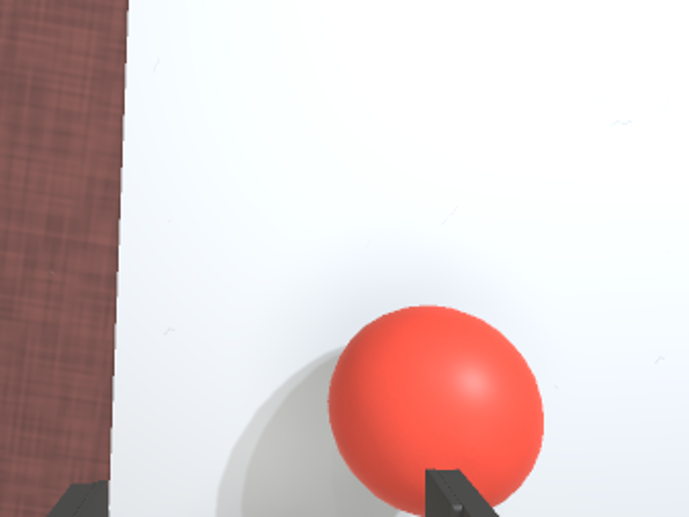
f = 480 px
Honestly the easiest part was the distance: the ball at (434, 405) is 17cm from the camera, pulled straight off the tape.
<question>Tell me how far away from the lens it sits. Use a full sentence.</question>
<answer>The z-distance from the camera to the ball at (434, 405) is 17cm.</answer>
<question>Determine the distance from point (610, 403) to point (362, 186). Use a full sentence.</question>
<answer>As the crow flies, point (610, 403) to point (362, 186) is 17cm.</answer>
